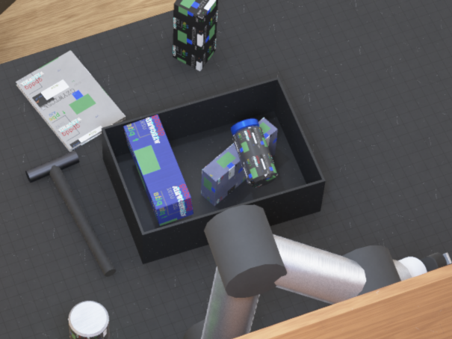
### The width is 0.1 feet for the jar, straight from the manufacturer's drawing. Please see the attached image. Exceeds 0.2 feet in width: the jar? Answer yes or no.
no

